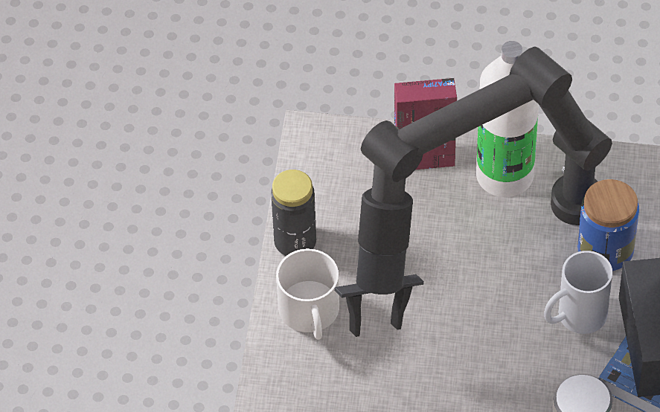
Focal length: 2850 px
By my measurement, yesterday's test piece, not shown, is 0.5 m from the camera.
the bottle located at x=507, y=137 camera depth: 4.2 m
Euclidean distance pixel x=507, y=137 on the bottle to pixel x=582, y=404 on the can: 0.4 m
